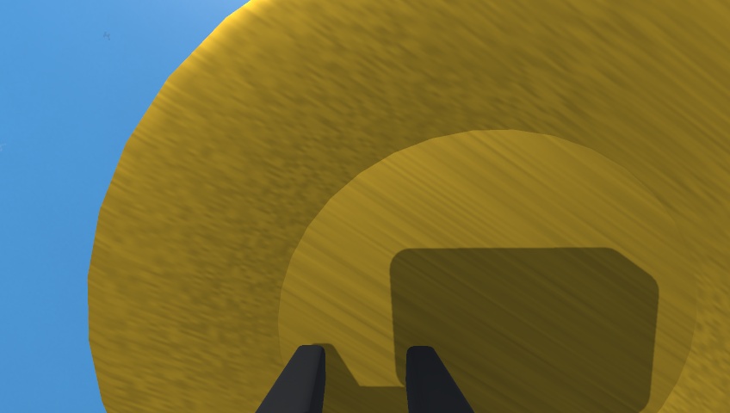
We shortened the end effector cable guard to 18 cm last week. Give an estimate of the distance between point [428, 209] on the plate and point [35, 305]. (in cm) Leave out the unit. 9.8
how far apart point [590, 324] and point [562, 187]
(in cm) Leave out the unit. 3.4
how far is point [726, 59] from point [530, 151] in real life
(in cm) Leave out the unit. 3.5
